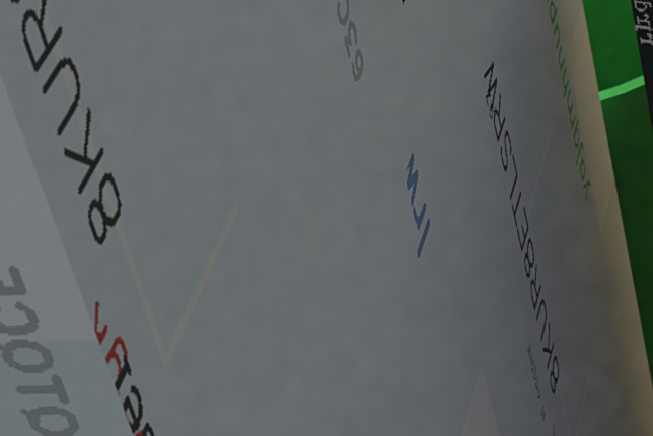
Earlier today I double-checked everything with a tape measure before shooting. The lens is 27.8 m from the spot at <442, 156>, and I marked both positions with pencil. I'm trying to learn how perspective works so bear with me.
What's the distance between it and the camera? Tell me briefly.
Roughly 27.8 cm. The 27.8 m figure must have the wrong number or unit.
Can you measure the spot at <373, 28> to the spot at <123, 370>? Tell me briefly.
Straight line: 8.4 cm.
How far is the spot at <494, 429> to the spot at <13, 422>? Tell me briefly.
Just about 12.6 cm.
